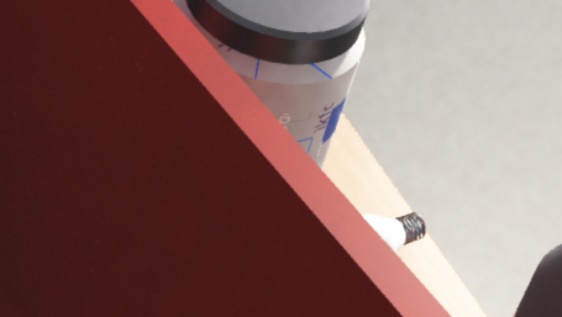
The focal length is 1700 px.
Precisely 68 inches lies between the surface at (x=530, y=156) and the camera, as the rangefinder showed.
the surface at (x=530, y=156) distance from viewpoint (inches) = 68
